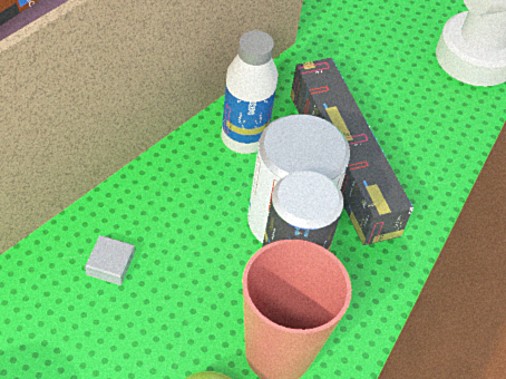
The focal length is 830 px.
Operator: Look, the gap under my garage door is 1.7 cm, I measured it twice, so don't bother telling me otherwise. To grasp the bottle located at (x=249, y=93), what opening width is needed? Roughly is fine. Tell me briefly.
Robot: Width-wise, the bottle located at (x=249, y=93) comes in at 4 cm.
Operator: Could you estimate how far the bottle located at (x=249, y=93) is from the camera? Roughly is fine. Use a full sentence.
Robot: The camera sees the bottle located at (x=249, y=93) at a depth of 74 cm.
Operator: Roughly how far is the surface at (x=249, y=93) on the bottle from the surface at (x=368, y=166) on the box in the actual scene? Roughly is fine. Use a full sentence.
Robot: Taking depth into account, the surface at (x=249, y=93) on the bottle and the surface at (x=368, y=166) on the box are 12 cm apart.
